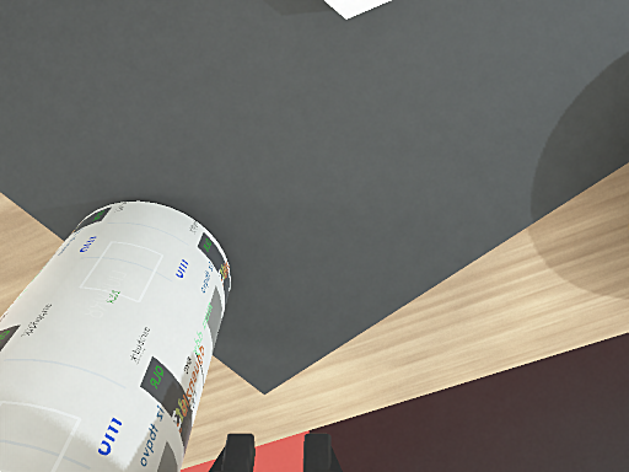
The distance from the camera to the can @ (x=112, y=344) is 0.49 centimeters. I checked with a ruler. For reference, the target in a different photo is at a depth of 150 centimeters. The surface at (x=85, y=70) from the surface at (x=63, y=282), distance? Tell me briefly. Straight line: 7.4 centimeters.
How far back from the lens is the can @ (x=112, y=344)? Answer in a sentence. I think there's been a mix-up: it looks like 13.5 centimeters, not 0.49 centimeters.
